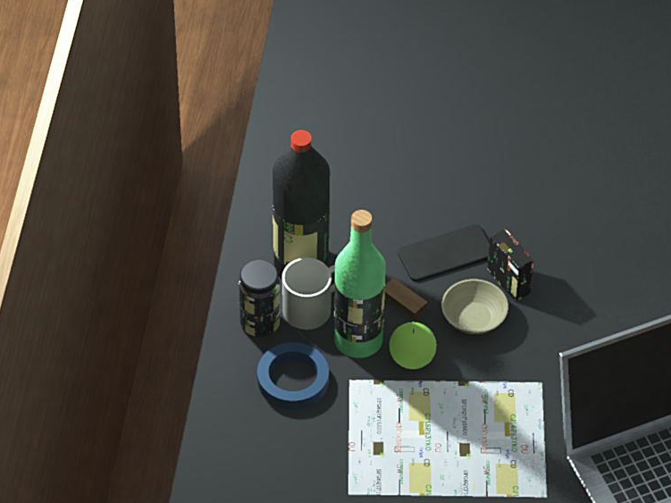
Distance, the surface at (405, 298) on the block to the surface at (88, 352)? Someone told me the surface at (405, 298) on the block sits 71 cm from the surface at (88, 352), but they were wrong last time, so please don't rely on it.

About 60 cm.

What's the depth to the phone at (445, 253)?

About 443 cm.

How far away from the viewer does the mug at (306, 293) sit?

About 438 cm.

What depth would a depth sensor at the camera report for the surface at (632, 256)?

About 444 cm.

